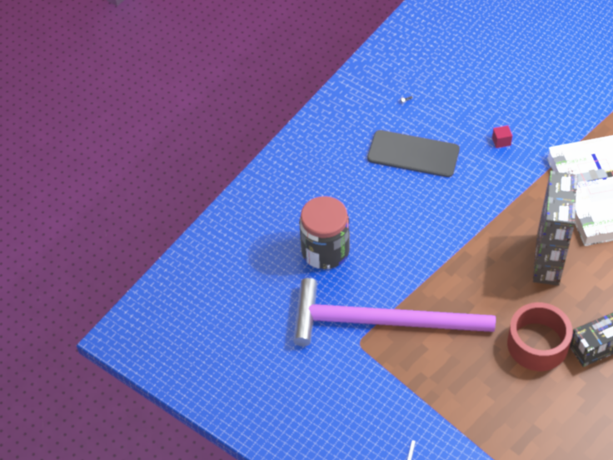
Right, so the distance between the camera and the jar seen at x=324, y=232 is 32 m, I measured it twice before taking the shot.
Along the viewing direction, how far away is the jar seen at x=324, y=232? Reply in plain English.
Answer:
I think there's been a mix-up: it looks like 1.8 m, not 32 m.
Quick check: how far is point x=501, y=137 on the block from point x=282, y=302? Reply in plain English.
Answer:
About 0.5 m.
